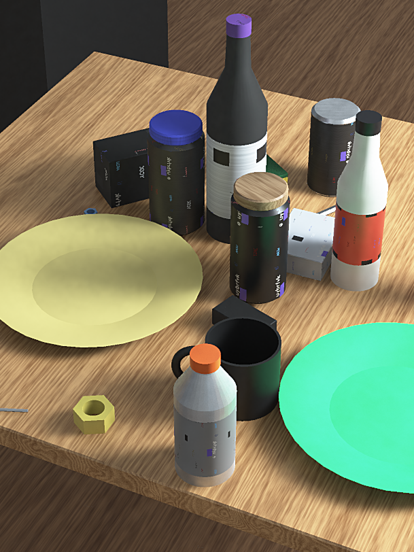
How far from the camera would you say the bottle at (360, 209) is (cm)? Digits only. 146
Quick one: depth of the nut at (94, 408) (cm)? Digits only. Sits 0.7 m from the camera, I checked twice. 70
